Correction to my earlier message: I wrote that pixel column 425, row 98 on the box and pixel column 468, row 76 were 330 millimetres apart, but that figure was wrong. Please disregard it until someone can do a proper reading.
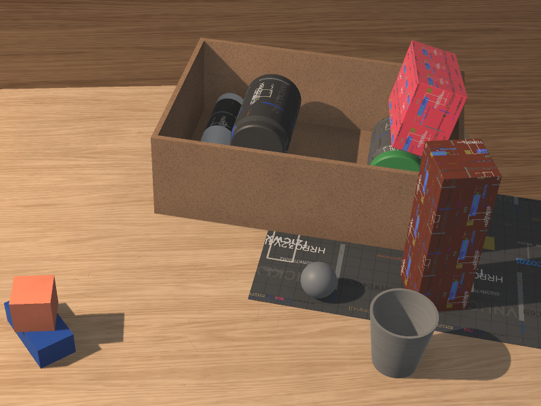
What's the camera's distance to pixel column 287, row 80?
about 1224 millimetres

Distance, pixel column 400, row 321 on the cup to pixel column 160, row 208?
about 355 millimetres

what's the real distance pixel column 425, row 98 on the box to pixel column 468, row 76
about 1959 millimetres

